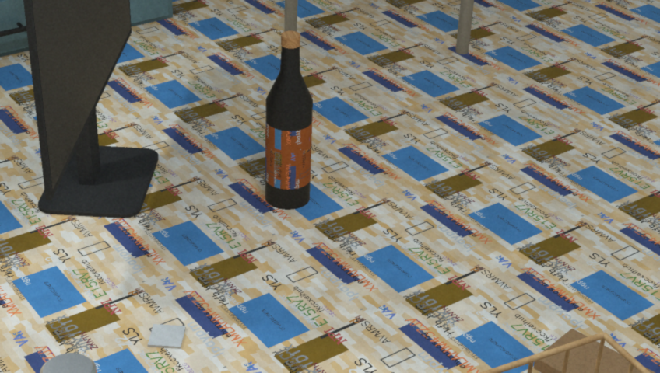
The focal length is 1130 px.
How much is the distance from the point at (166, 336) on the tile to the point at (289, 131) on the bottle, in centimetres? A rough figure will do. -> It comes to 41 cm.
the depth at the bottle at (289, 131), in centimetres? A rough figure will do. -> Somewhere near 180 cm.
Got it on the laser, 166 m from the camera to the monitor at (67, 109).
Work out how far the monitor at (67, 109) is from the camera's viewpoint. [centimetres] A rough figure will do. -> I think there's been a mix-up: it looks like 166 cm, not 166 m.
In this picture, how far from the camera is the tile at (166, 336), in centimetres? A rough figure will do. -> Roughly 158 cm.
